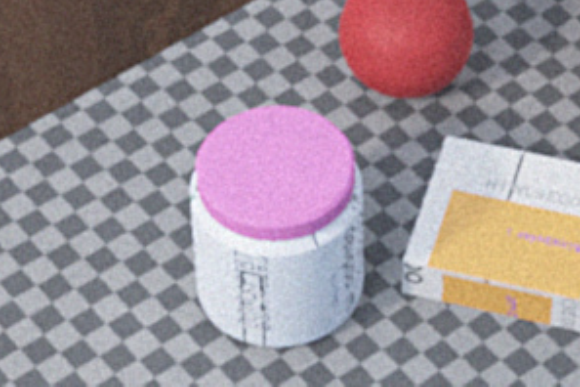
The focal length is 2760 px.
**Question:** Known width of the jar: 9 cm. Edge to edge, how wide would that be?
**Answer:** 9 cm

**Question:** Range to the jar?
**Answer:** 145 cm

